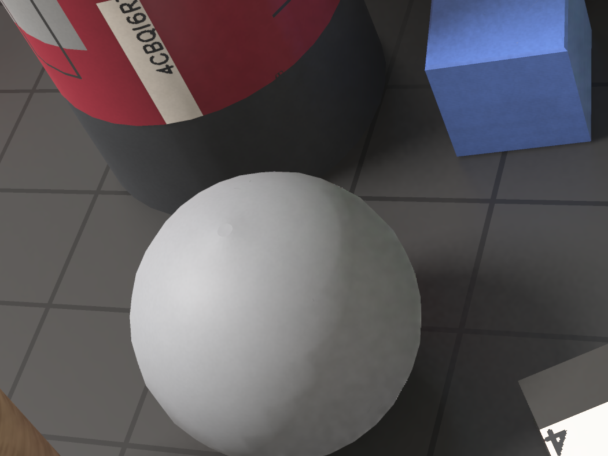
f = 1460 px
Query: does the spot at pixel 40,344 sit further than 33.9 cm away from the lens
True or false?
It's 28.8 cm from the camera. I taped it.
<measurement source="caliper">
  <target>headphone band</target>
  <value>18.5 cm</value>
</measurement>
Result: false
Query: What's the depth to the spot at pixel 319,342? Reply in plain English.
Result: The distance from the camera to the spot at pixel 319,342 is 21.9 cm.
